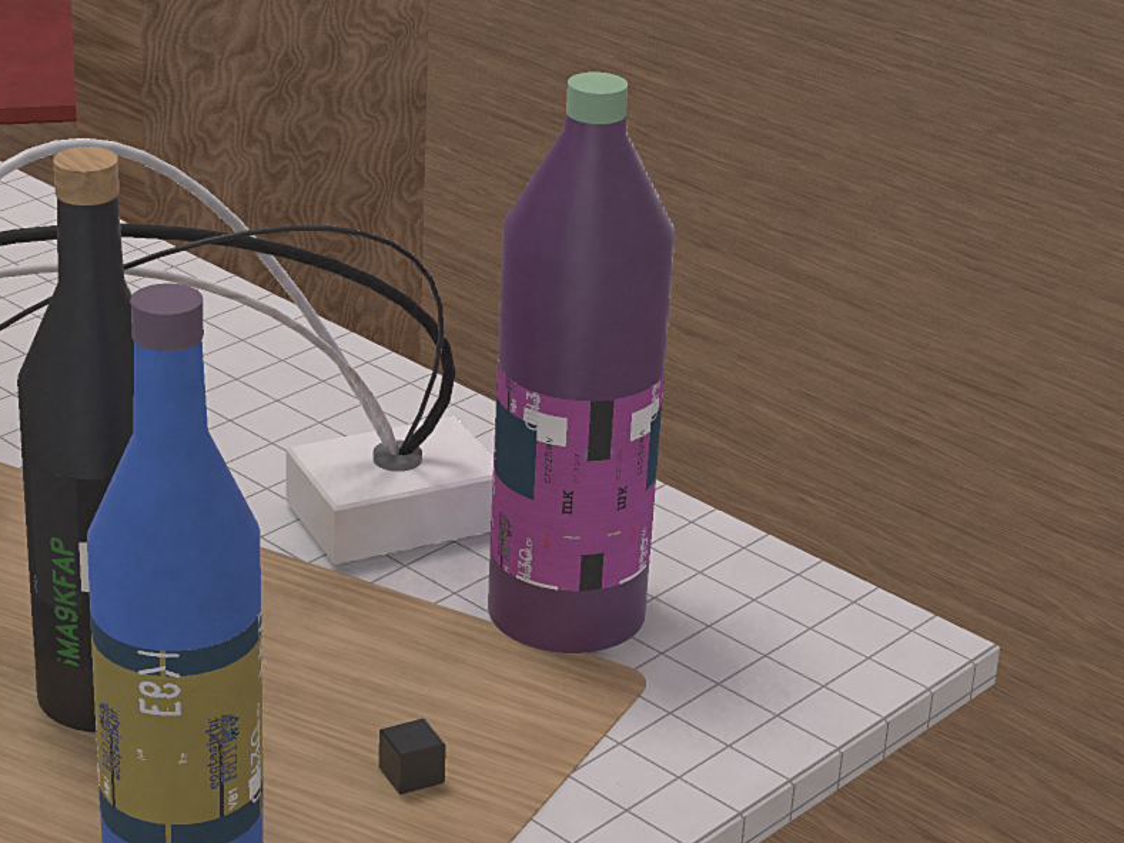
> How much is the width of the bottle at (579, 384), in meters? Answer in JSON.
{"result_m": 0.09}
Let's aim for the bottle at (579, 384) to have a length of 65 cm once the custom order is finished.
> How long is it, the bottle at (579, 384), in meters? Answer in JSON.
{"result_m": 0.32}
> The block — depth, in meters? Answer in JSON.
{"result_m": 1.25}
